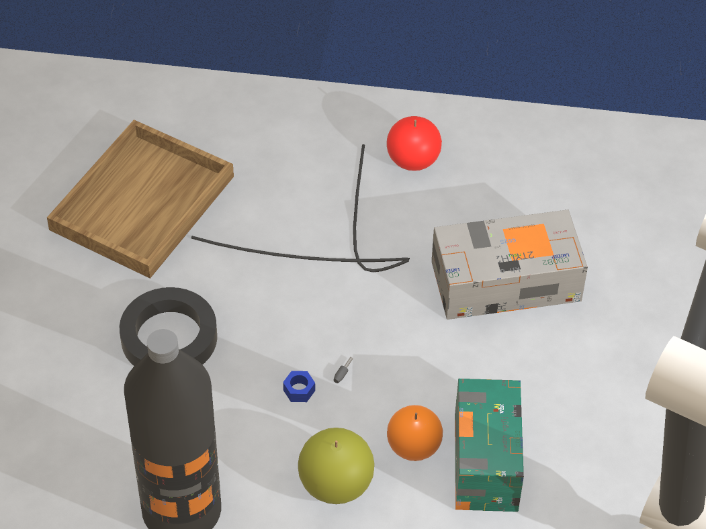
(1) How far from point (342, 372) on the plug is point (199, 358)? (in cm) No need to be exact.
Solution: 17 centimeters
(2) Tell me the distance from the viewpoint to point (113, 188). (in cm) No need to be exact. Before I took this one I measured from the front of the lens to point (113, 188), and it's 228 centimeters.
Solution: 228 centimeters
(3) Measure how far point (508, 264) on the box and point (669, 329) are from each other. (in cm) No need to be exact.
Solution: 21 centimeters
